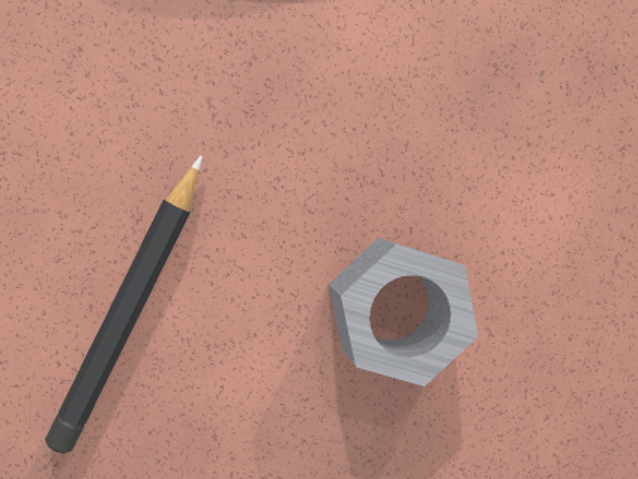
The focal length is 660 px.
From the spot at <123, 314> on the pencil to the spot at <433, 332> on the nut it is 9.6 centimeters.
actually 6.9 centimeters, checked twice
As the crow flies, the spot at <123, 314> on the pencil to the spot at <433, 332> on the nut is 6.9 centimeters.
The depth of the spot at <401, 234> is 15.6 centimeters.
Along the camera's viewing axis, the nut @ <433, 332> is 15 centimeters out.
